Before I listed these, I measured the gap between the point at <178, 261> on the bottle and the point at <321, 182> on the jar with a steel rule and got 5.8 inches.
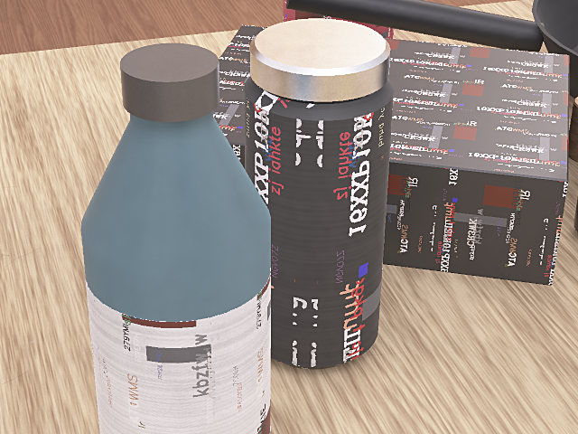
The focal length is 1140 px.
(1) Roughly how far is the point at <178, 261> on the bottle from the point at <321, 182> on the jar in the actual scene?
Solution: 5.8 inches
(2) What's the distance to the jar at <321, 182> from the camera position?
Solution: 21.7 inches
